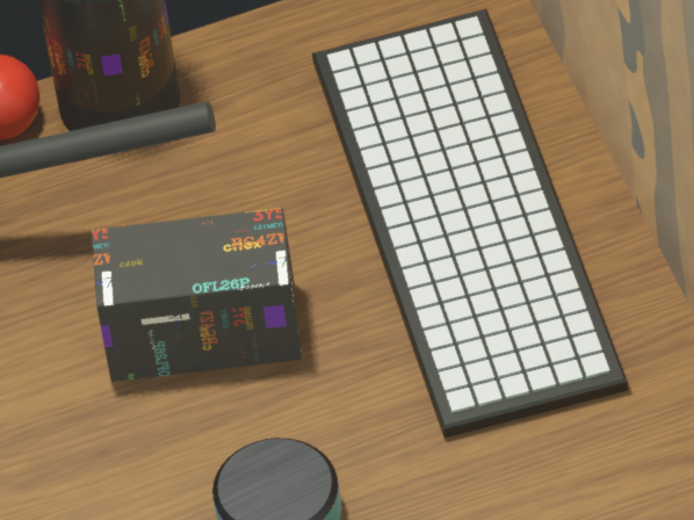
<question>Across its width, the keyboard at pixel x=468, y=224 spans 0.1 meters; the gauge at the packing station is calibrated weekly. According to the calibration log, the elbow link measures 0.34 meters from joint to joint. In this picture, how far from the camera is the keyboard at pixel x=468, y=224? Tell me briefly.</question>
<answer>The camera is separated from the keyboard at pixel x=468, y=224 by 3.31 meters.</answer>
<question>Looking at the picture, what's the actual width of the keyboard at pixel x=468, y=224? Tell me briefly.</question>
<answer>The width of the keyboard at pixel x=468, y=224 is 0.1 meters.</answer>
